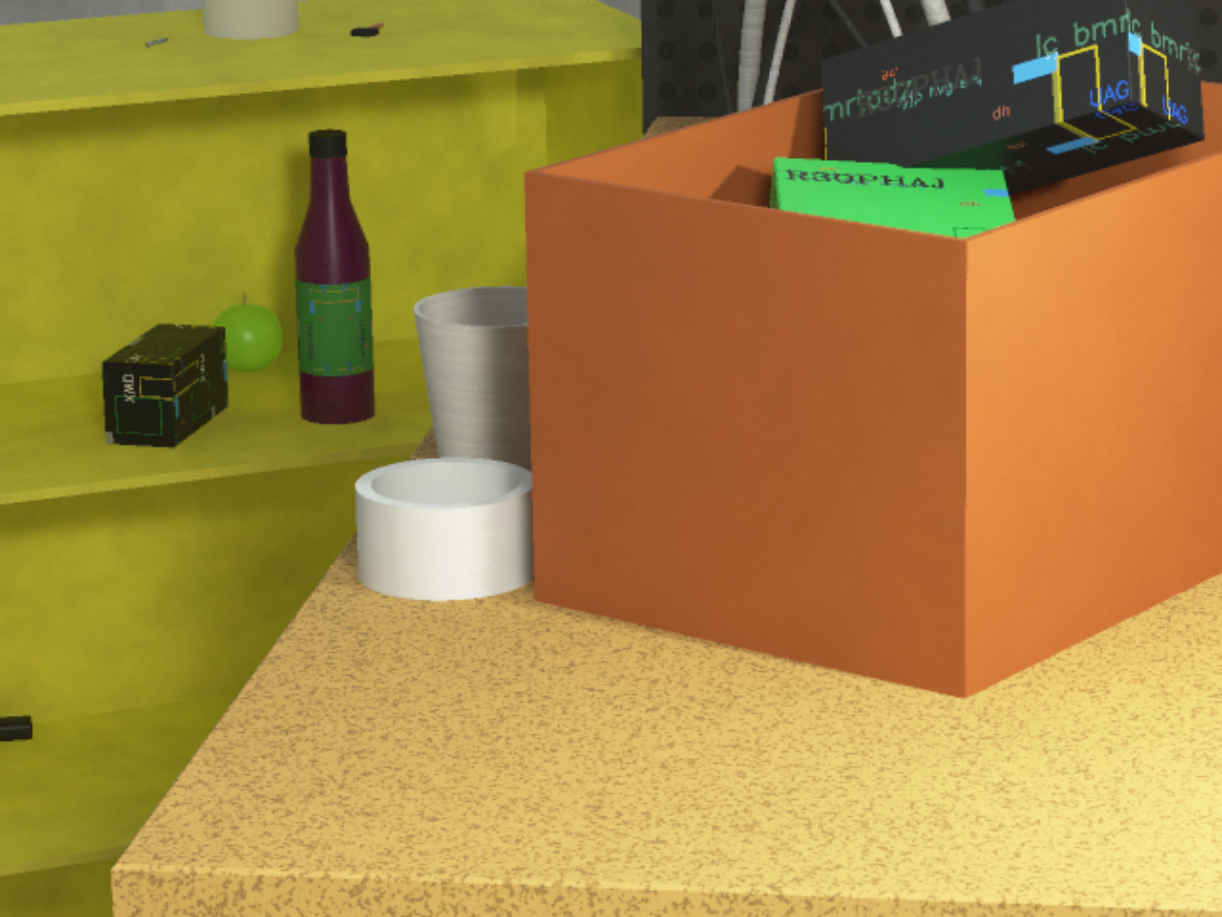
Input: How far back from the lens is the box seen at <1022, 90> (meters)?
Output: That's 2.2 meters.
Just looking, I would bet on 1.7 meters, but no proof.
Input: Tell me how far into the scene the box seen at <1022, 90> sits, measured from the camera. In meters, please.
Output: Somewhere near 2.2 meters.
